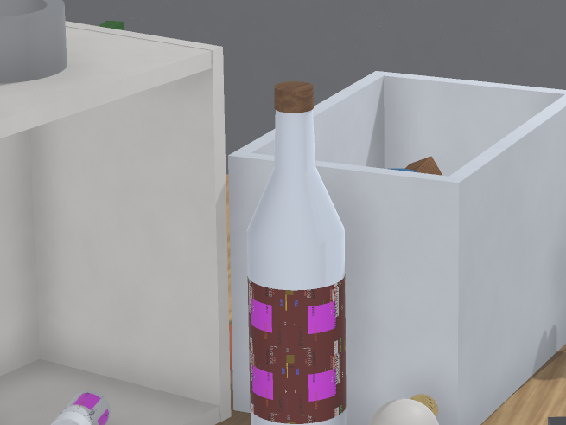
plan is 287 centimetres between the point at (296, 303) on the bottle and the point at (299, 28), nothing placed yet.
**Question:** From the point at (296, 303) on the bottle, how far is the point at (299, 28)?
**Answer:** It comes to 288 centimetres.

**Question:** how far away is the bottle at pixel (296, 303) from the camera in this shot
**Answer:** It's 199 centimetres away.

